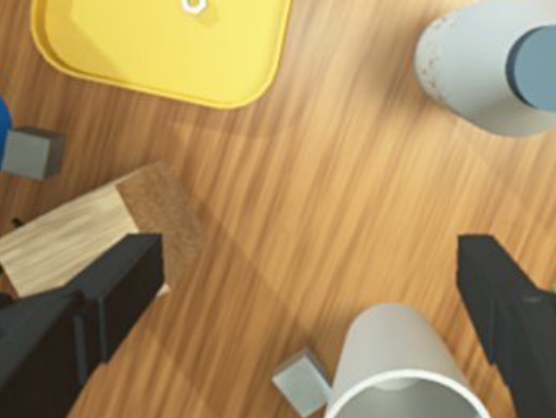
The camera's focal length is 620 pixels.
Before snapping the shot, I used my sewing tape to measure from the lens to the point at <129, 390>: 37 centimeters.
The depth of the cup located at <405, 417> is 33 centimeters.
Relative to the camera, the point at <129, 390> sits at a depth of 37 centimeters.
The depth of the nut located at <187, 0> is 31 centimeters.
